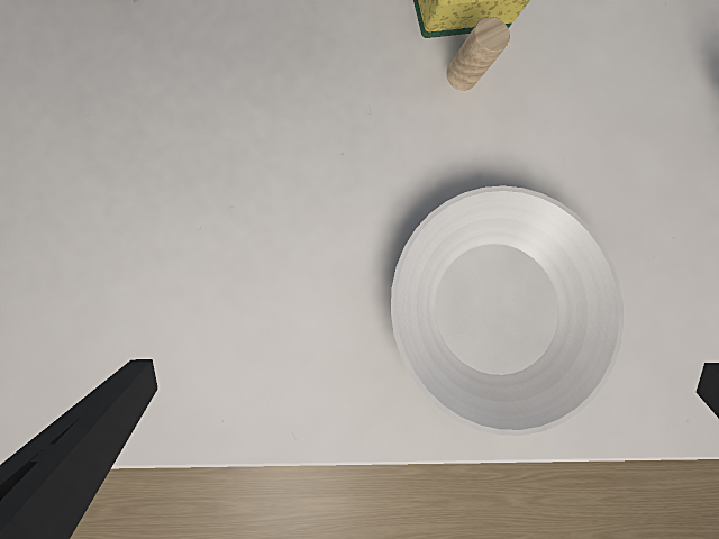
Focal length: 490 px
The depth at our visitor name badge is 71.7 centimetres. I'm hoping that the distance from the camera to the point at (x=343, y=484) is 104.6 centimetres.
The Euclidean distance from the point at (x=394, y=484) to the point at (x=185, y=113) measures 112.7 centimetres.
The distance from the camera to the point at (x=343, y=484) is 118.7 centimetres.
